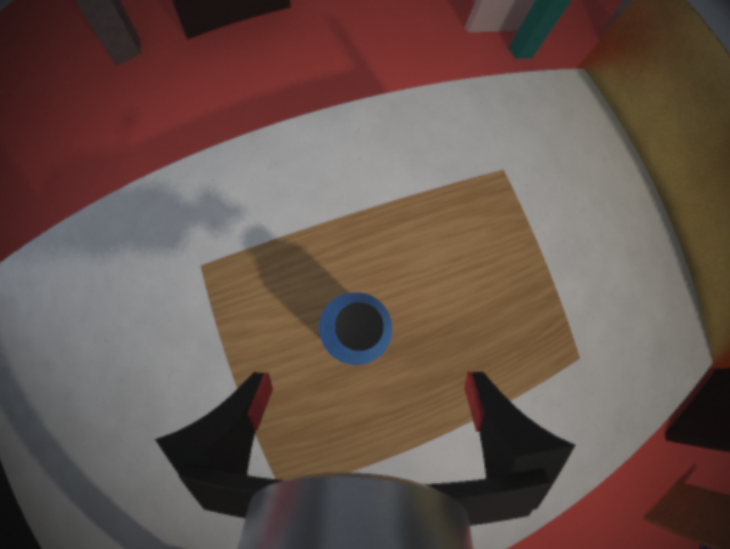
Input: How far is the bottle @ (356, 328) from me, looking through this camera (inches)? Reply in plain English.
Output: Measured from the camera, the bottle @ (356, 328) is 8.1 in away.
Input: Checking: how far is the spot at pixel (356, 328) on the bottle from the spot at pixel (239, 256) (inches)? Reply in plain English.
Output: Going straight from the spot at pixel (356, 328) on the bottle to the spot at pixel (239, 256) covers 7.6 in.
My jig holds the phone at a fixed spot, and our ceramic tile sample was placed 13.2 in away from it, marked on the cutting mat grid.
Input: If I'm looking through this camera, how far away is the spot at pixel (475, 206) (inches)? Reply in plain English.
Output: The spot at pixel (475, 206) is at a depth of 14.8 in.
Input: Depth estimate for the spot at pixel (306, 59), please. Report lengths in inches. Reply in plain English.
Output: The z-distance from the camera to the spot at pixel (306, 59) is 51.5 in.
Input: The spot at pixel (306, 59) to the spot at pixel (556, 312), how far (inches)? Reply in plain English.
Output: The Euclidean distance from the spot at pixel (306, 59) to the spot at pixel (556, 312) measures 58 in.
